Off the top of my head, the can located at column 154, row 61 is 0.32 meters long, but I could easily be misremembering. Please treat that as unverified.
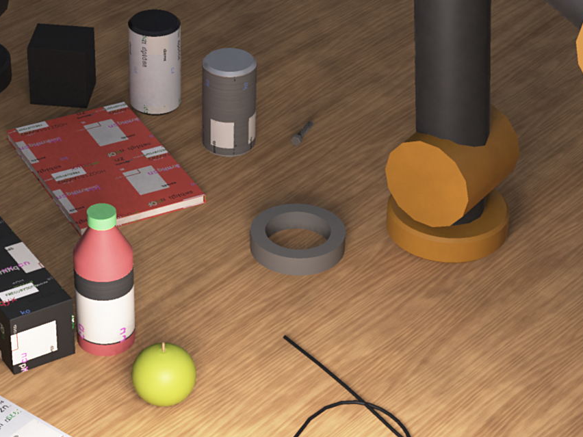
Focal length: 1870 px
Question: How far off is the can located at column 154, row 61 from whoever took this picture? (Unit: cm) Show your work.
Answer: Physical size ~ 13.3 cm
Edges: (154, 9), (155, 115)
Size in the image = sqrt((155 - 154)**2 + (115 - 9)**2) = 106 px
Depth = focal length * physical size / size in the image = 1870 * 13.3 / 106 = 234.6 cm
